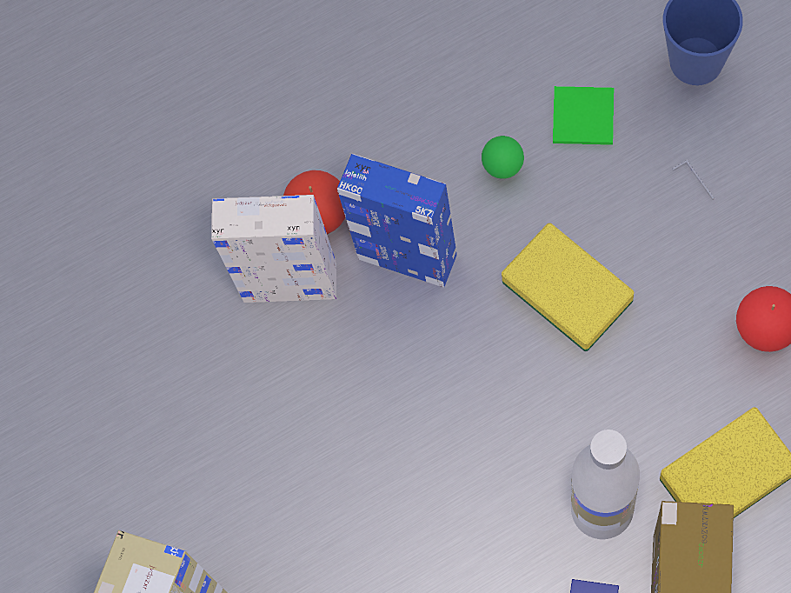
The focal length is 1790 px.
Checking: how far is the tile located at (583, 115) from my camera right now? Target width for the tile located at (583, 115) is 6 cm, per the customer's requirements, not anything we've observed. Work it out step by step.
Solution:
True size ~ 6.0 cm
Edges: (554, 114), (613, 116)
Size in the image = sqrt((613 - 554)**2 + (116 - 114)**2) = 59 px
Depth = focal length * true size / size in the image = 1790 * 6.0 / 59 = 182.0 cm
